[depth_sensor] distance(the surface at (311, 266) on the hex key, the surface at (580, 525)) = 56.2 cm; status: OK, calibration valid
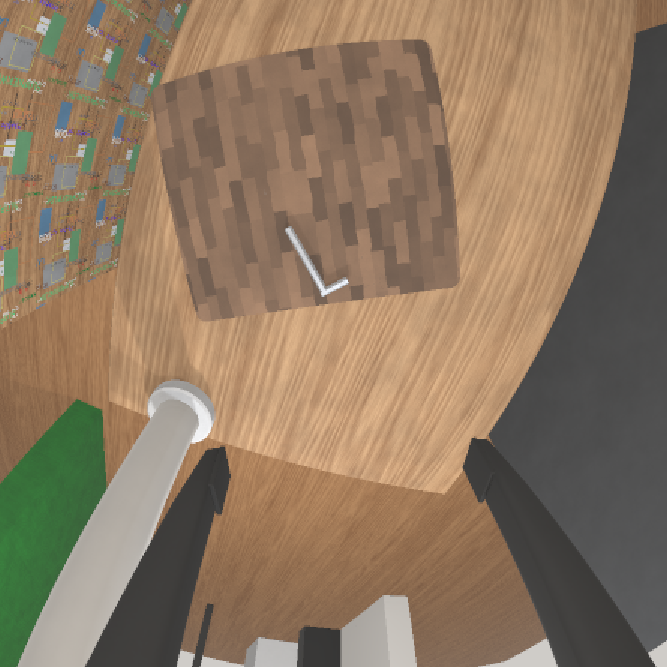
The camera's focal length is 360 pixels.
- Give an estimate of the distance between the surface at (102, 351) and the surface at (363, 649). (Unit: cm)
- Straight line: 231.2 cm.
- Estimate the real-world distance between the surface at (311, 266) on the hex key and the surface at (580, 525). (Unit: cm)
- Based on your figure, 56.2 cm.
